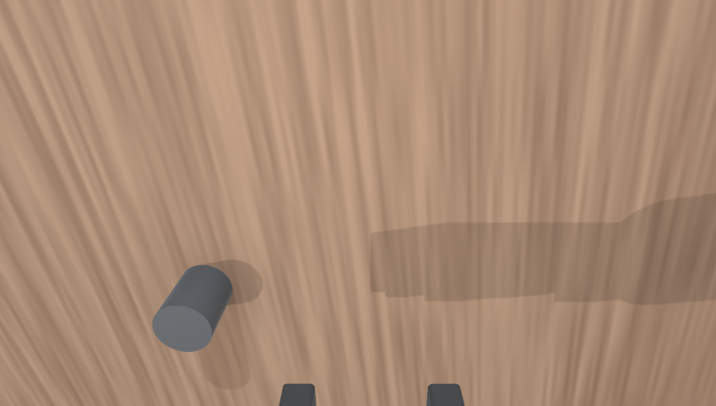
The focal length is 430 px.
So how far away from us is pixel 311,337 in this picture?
7.2 inches

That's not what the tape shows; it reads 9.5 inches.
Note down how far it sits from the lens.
9.5 inches

